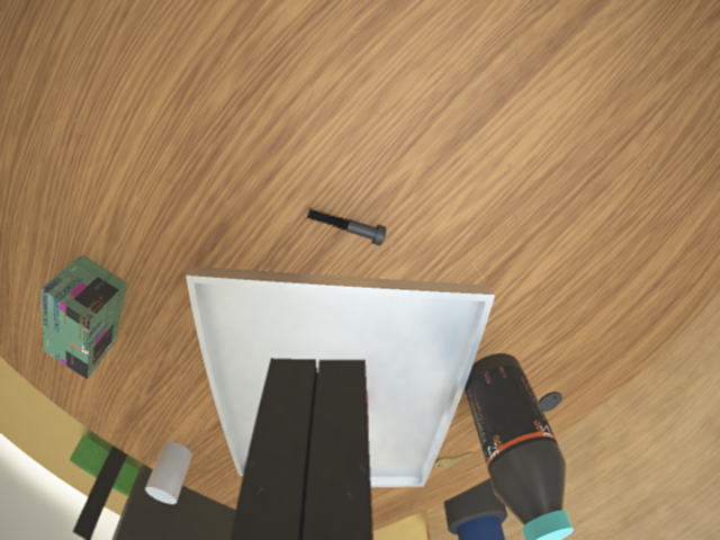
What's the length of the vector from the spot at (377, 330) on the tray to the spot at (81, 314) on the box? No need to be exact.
21 centimetres
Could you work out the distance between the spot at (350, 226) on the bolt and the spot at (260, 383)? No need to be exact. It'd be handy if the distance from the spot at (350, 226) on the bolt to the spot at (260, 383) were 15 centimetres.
16 centimetres
